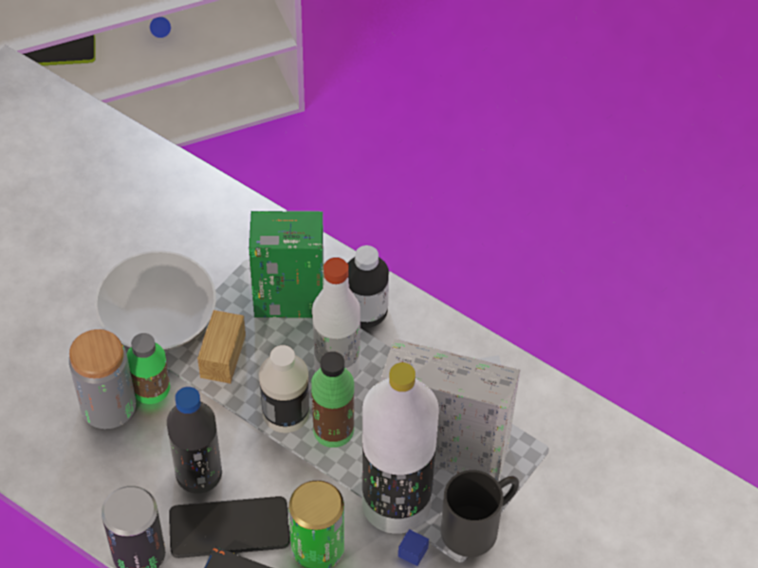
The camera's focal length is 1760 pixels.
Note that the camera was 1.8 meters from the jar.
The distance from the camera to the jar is 1.8 meters.
